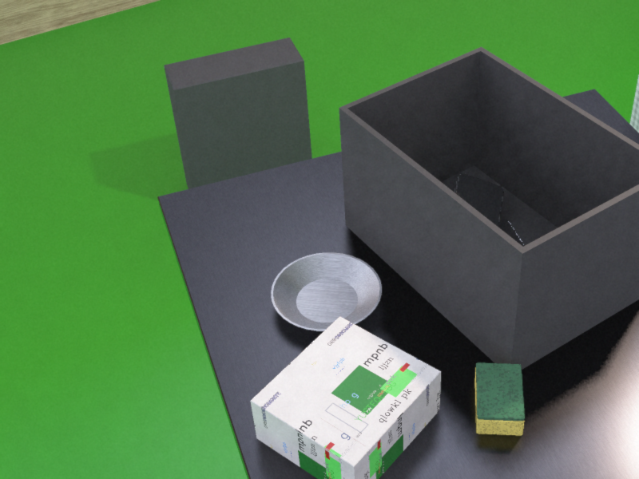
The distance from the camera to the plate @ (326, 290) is 142.3 centimetres.
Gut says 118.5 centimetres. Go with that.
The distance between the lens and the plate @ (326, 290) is 142.3 centimetres.
